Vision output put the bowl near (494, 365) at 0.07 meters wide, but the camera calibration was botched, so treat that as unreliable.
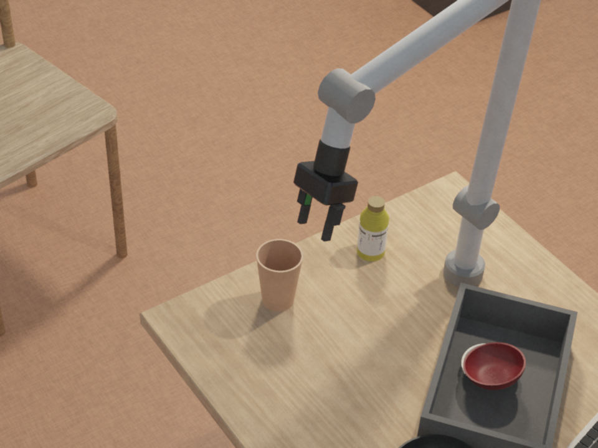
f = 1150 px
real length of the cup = 0.12 meters
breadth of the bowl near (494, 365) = 0.1 meters
